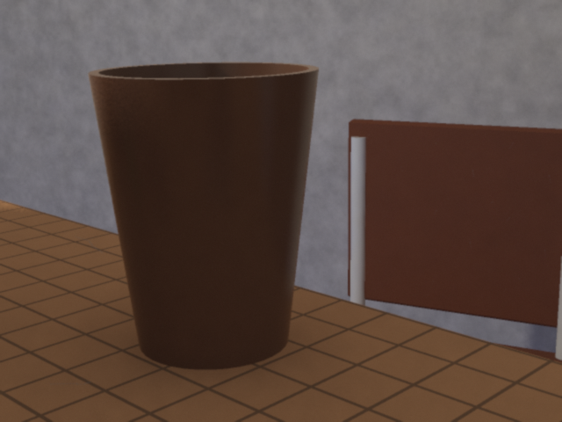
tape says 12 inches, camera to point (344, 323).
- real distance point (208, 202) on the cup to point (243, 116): 1 inch
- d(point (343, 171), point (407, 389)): 87 inches
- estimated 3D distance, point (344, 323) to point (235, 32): 90 inches
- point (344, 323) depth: 12 inches
